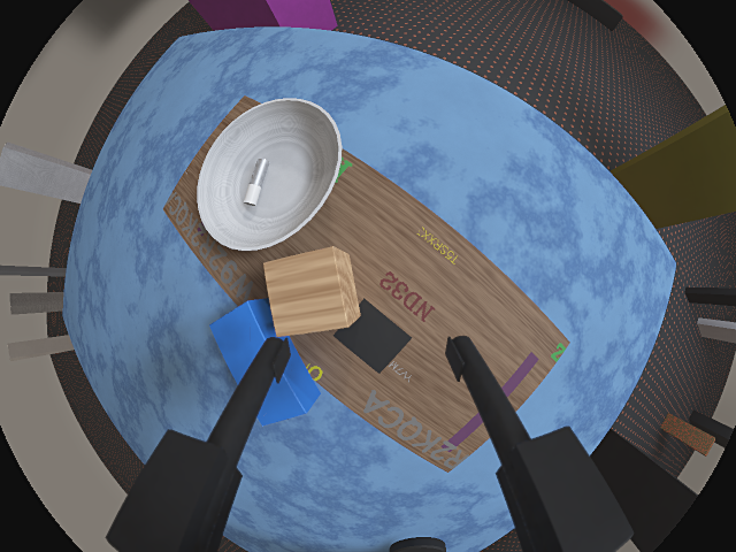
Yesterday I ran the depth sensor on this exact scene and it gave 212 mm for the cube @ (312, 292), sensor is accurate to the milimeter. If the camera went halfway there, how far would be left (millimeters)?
106
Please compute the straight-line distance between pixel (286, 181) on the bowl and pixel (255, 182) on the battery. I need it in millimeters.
41
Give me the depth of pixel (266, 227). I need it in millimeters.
281
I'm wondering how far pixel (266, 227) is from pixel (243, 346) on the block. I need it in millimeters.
144
